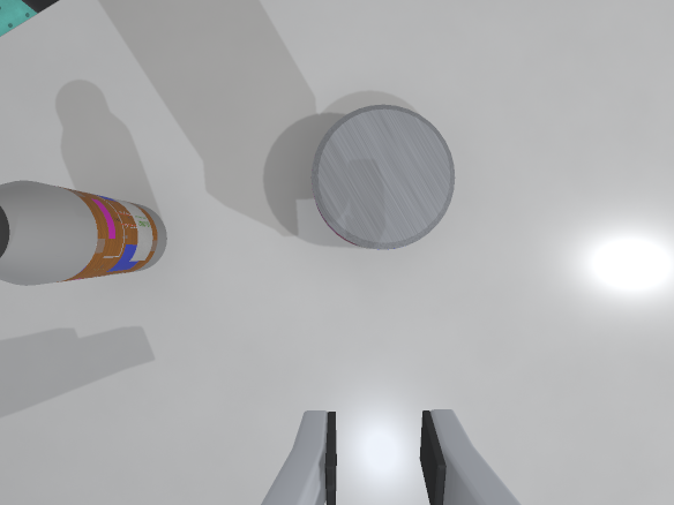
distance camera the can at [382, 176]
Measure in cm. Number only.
23.5
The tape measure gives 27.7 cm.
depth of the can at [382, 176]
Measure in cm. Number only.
27.7
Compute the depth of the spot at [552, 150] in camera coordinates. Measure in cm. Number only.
32.1
